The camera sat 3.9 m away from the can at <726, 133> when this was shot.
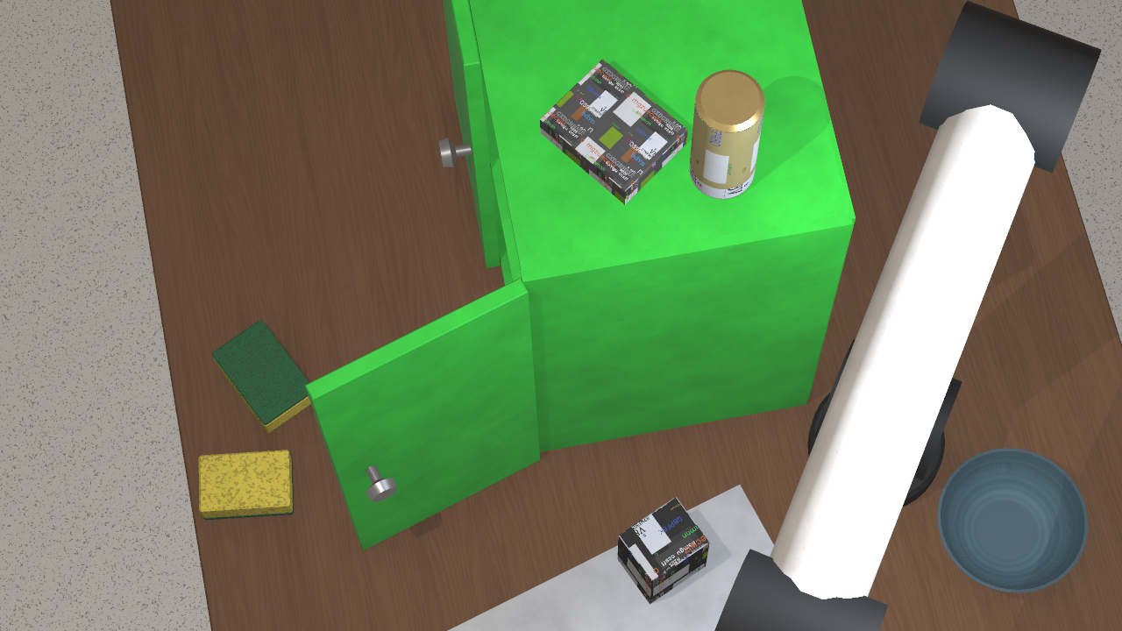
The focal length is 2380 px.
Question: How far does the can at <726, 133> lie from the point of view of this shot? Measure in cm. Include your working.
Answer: Depth = 390.0 cm (your figure)
No estimate is needed, so the answer is 390.0 cm.
